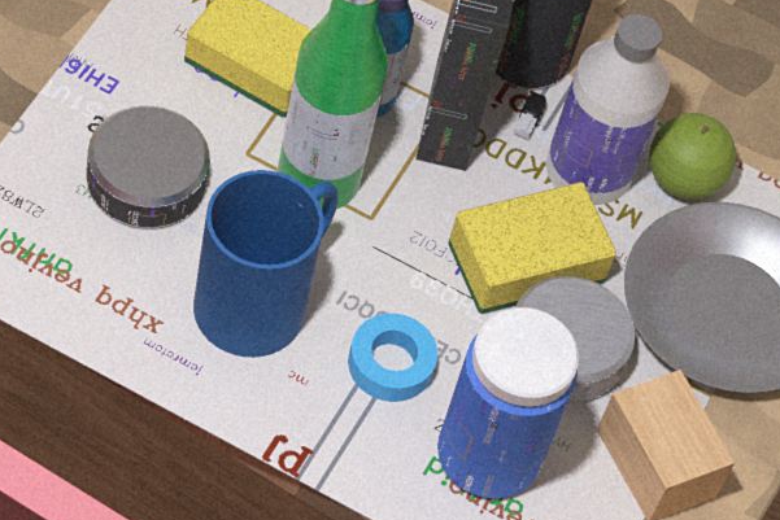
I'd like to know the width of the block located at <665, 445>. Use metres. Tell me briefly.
0.07 m
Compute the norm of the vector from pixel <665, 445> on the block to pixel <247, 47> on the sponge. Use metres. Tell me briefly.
0.42 m or so.
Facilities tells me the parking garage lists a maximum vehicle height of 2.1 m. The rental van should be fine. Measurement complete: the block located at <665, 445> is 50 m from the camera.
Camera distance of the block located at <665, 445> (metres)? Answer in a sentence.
That 50 m doesn't fit this picture. I'd estimate 1.69 m.
